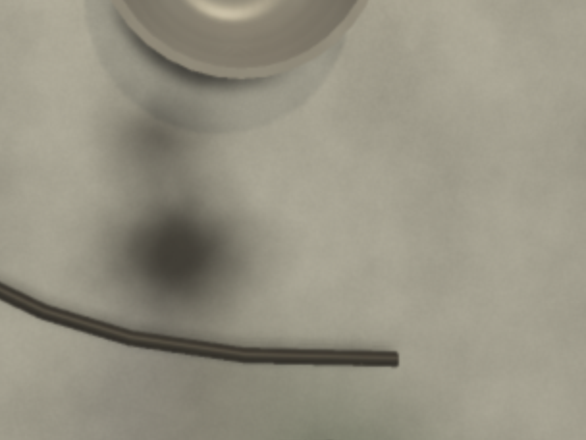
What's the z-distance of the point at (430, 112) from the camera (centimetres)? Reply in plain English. Somewhere near 27.5 cm.
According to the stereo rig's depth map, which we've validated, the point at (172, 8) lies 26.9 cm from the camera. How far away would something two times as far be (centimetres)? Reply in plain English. Going by the figure you gave, it's 53.8 cm.
